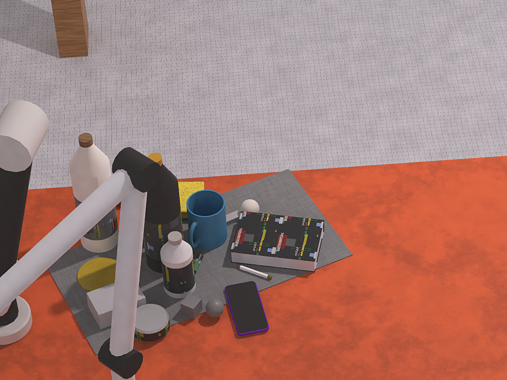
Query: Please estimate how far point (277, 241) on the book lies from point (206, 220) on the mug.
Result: roughly 0.17 metres
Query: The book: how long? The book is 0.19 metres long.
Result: It's 0.19 metres long.
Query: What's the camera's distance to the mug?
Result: 3.56 metres from the camera.
